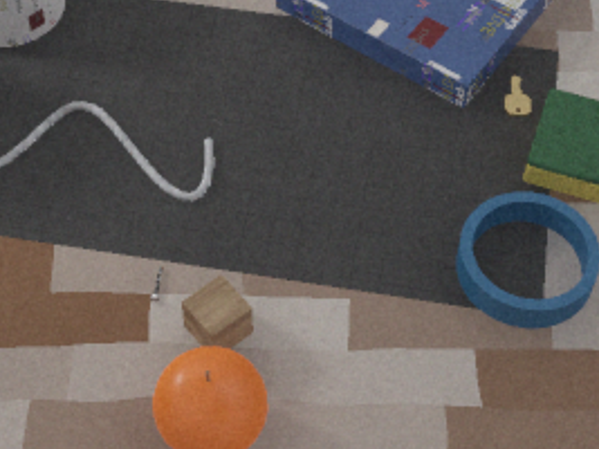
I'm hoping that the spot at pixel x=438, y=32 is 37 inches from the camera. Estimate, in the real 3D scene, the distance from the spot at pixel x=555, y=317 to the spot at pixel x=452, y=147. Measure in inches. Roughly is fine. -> 6
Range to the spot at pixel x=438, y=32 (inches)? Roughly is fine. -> 38
